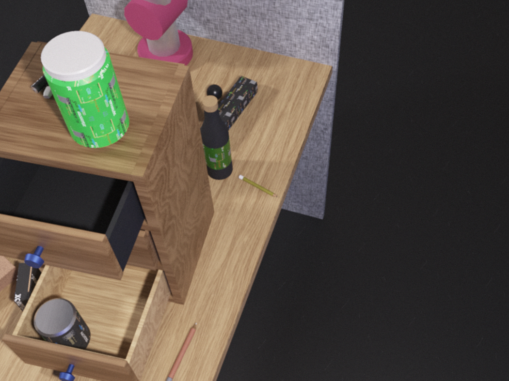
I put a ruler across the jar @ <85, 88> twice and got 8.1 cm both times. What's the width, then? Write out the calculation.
True size: about 8.1 cm (as stated)
There's nothing to calculate: the width is 8.1 cm.
